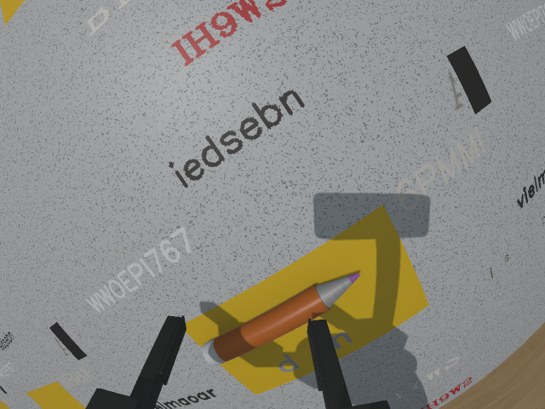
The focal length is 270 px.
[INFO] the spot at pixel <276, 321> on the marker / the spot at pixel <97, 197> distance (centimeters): 13.1
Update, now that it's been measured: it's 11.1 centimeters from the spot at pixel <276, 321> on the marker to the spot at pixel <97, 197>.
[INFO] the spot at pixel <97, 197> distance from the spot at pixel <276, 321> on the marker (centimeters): 11.1
